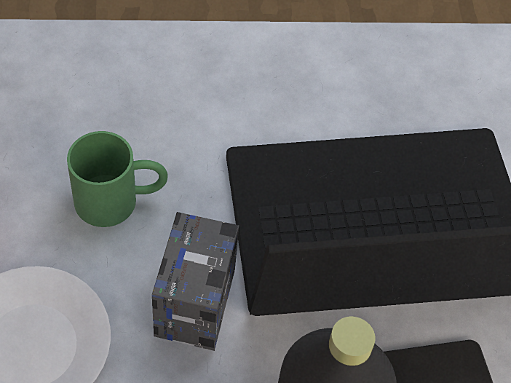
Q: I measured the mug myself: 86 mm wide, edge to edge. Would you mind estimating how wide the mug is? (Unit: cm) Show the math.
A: Real size = 8.6 cm, as given
So the width is 8.6 cm.
